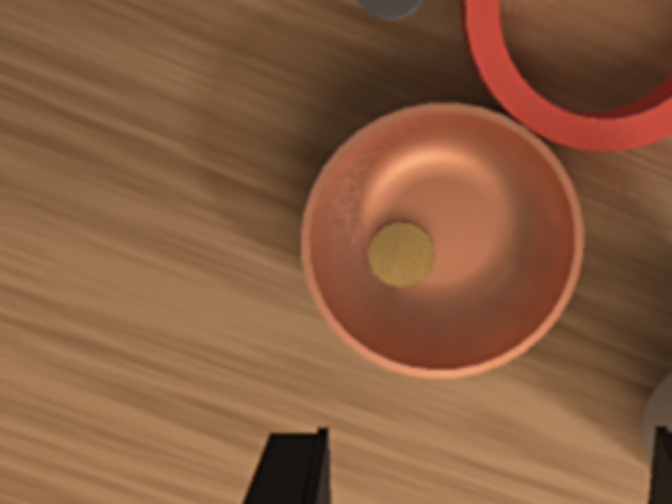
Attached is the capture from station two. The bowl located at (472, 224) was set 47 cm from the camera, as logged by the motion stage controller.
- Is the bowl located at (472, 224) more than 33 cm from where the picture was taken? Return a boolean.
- true
